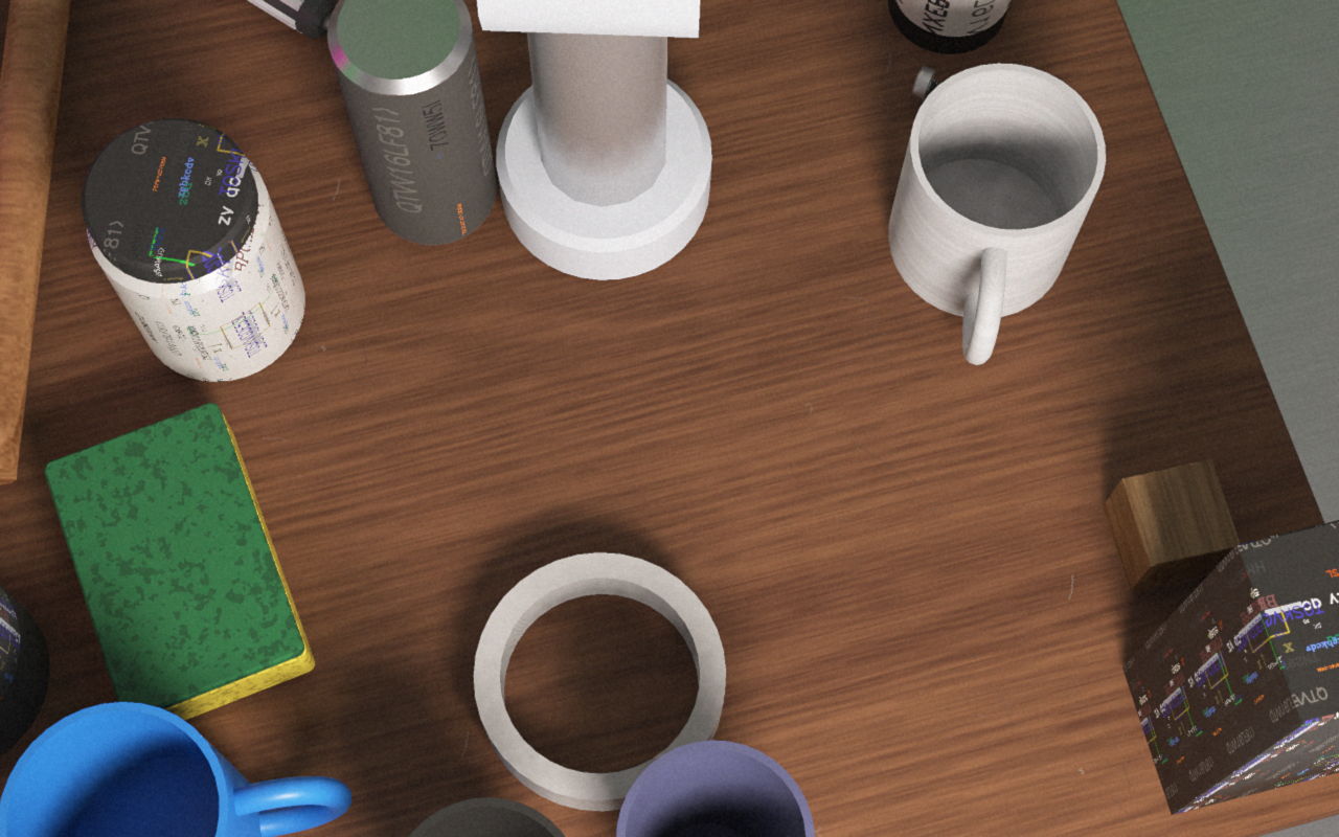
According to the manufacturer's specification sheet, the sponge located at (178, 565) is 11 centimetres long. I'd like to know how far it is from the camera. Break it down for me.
Physical size = 11.0 cm (from the question)
Edge pixels: (127, 433), (224, 705)
Apparent size = sqrt((224 - 127)**2 + (705 - 433)**2) = 289 px
Focal length ~ 2000 px
Distance = focal length * physical size / apparent size = 2000 * 11.0 / 289 = 76.1 cm
